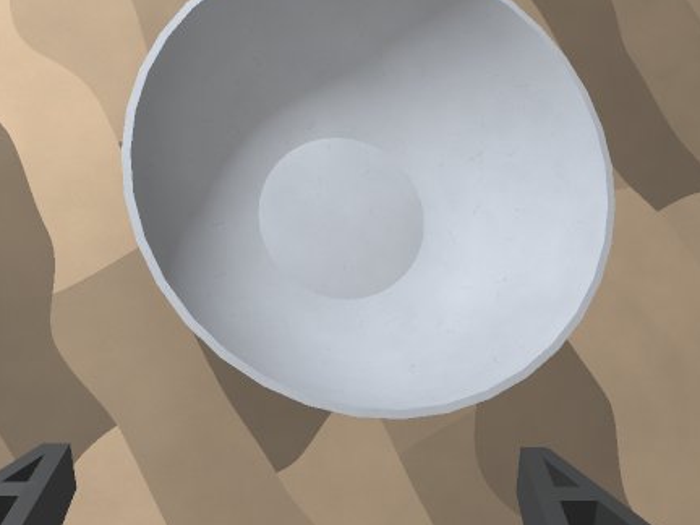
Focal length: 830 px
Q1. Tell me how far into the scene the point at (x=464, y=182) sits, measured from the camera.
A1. 373 mm

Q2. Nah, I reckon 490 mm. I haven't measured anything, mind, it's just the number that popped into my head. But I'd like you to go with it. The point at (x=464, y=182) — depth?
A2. 373 mm

